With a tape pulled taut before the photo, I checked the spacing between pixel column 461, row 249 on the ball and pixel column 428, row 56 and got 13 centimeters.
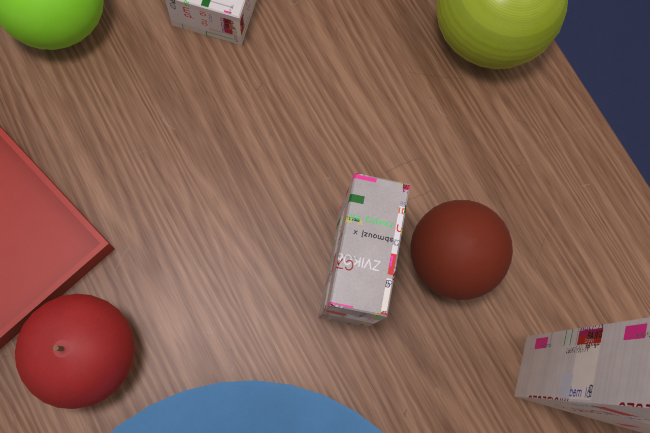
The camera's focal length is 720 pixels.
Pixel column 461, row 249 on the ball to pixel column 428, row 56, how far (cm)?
13 centimeters

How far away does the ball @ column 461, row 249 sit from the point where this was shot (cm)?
33.7 centimeters

